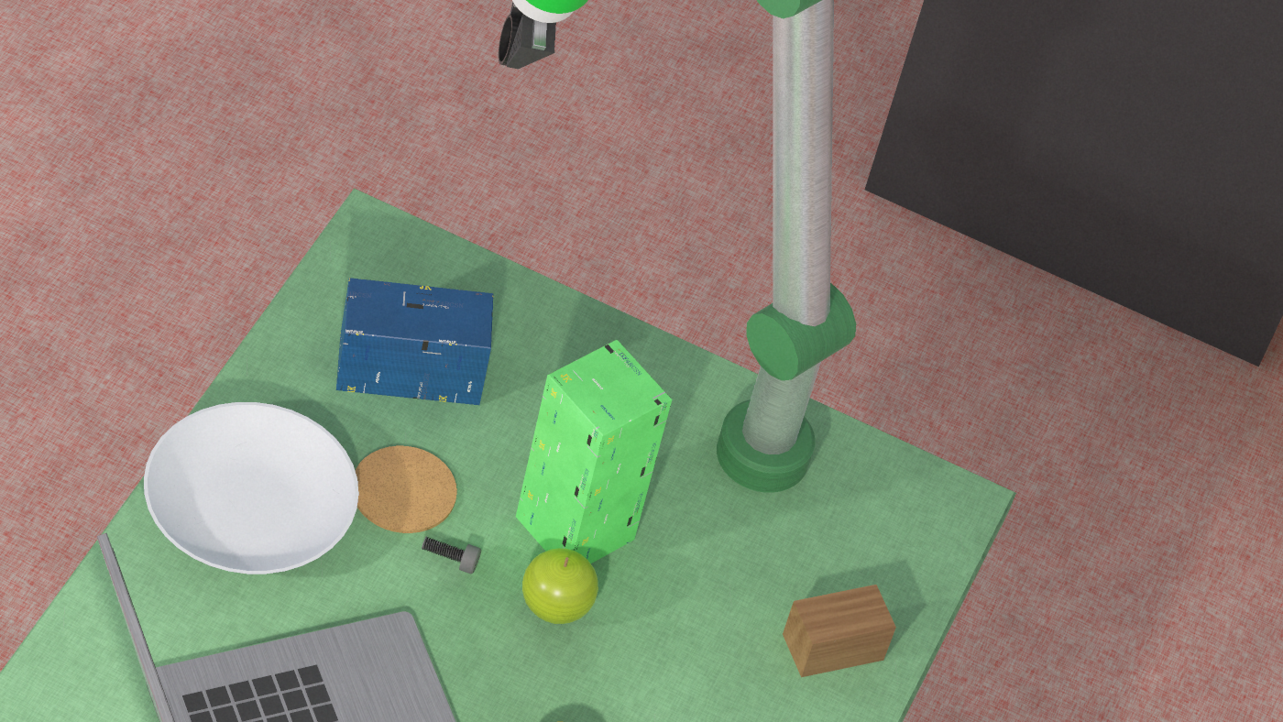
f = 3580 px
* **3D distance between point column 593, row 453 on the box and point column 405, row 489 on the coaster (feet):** 0.7
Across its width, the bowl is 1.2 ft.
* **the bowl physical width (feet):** 1.2
